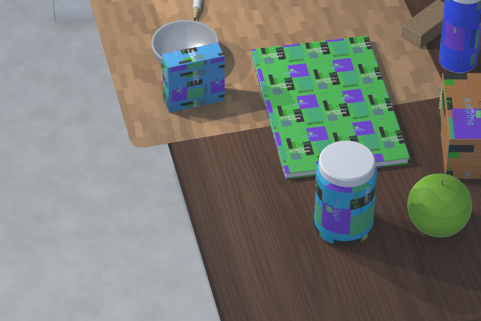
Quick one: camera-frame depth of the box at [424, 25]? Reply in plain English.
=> The depth at the box at [424, 25] is 270 cm.
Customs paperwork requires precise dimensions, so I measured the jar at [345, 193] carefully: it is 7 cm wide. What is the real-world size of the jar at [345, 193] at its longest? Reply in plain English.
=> The span of the jar at [345, 193] along its longest direction is 13 cm.
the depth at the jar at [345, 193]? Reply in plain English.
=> The depth at the jar at [345, 193] is 225 cm.
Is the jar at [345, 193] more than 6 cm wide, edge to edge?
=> Yes.
